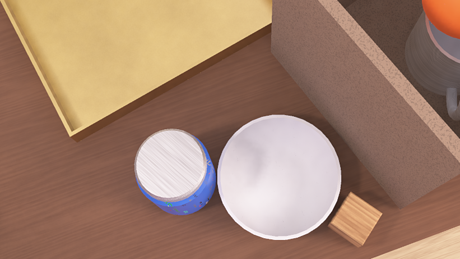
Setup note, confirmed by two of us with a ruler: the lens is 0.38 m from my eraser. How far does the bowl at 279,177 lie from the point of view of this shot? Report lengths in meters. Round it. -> 0.64 m
